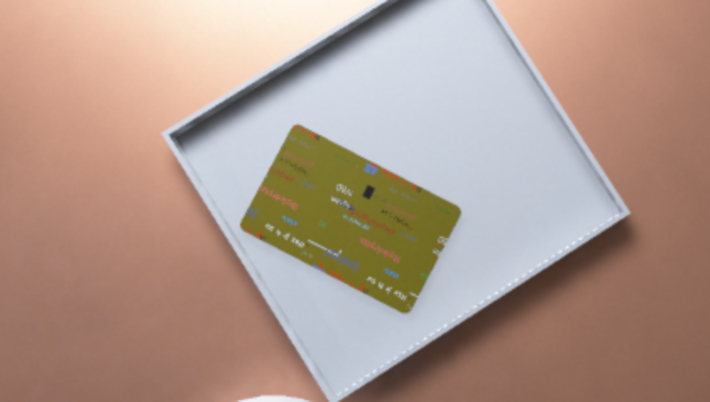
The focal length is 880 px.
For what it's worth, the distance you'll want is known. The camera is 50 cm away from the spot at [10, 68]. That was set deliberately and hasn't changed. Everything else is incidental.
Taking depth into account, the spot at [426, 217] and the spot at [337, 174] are 5 cm apart.
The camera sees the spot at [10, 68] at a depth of 50 cm.
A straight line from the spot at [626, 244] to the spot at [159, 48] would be 27 cm long.
